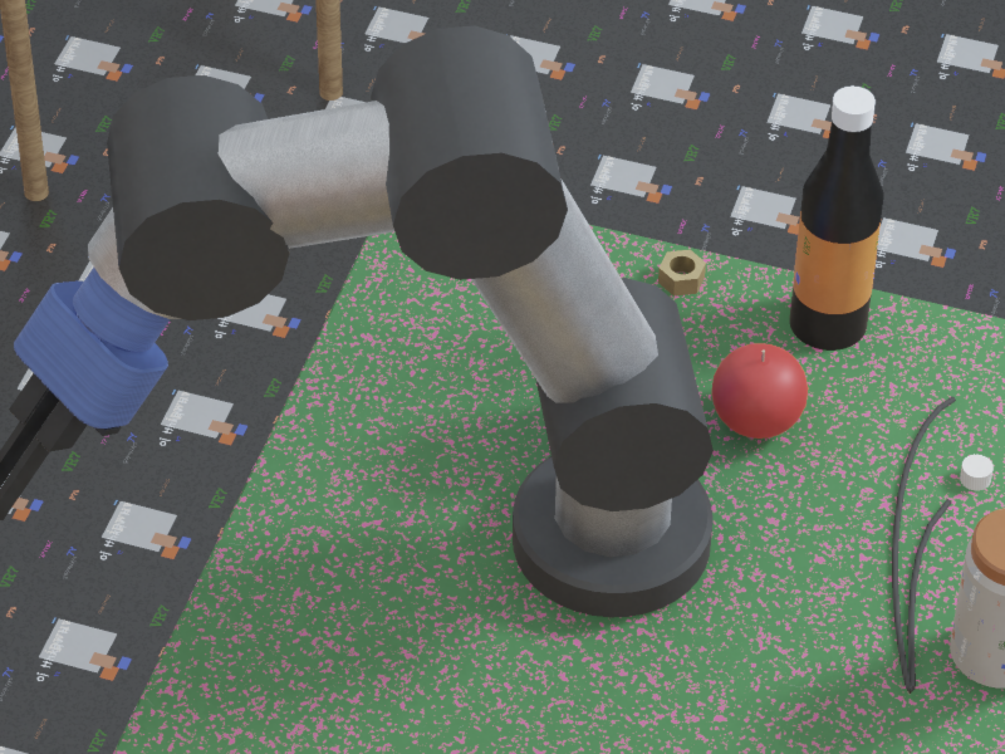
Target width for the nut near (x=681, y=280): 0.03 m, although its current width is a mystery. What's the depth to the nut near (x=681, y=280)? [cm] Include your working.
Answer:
Physical size ≈ 3.5 cm
Edge pixels: (658, 273), (704, 273)
Size in the image = 704 - 658 = 46 px
Focal length ≈ 3340 px
Distance from the camera = focal length × physical size / size in the image = 3340 × 3.5 / 46 = 254.1 cm
